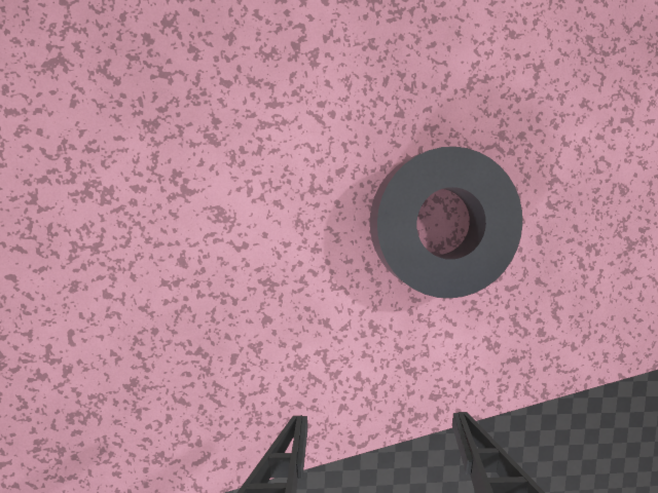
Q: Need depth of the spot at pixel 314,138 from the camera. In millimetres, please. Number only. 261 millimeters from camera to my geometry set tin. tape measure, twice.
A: 205
